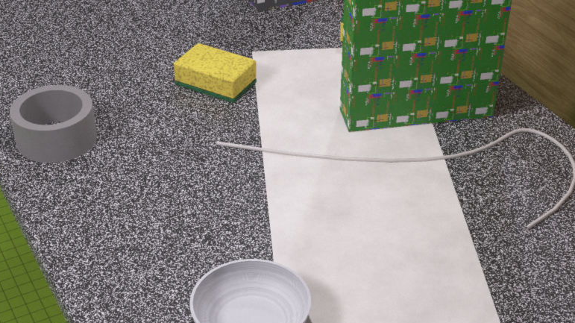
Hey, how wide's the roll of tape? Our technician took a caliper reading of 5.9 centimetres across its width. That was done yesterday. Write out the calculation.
True span = 5.9 cm, as given
Answer: 5.9 cm
